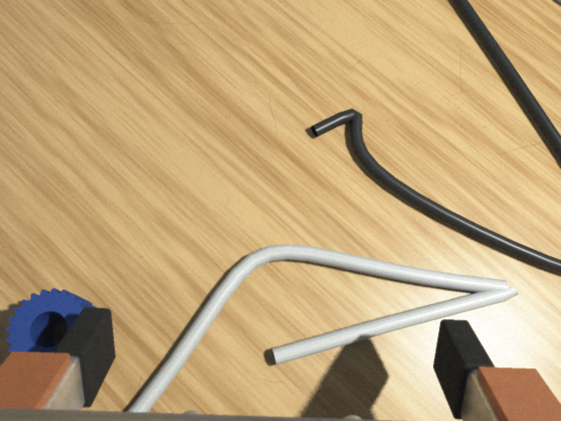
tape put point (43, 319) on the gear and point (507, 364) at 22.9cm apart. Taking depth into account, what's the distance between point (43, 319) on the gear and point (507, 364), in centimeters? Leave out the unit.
22.9
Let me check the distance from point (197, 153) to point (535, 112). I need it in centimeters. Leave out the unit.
20
